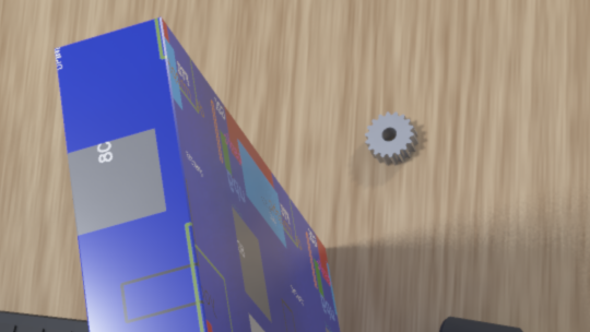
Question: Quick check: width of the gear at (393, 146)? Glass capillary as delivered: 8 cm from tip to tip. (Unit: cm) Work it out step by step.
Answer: Depth ≈ 127.3 cm
Edges: (371, 150), (412, 126)
Size in pixels = √((412 - 371)² + (150 - 126)²) = 48 px
Focal length ≈ 2130 px
True size = depth × size in pixels / focal length = 127.3 × 48 / 2130 = 2.9 cm
